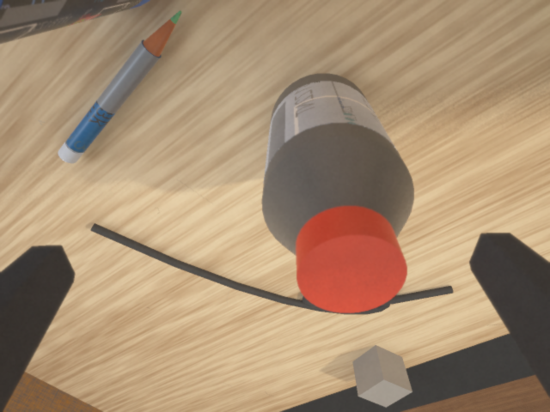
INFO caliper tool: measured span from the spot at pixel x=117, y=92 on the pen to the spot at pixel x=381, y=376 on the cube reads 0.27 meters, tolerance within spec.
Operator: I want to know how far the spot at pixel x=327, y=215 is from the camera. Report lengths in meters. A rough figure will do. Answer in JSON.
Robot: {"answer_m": 0.1}
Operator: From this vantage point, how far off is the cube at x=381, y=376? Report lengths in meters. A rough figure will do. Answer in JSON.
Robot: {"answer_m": 0.28}
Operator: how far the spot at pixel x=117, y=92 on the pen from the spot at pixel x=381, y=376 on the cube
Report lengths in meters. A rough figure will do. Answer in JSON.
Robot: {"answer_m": 0.27}
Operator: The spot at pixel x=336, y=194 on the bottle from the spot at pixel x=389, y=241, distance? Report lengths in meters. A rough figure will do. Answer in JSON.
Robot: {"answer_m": 0.02}
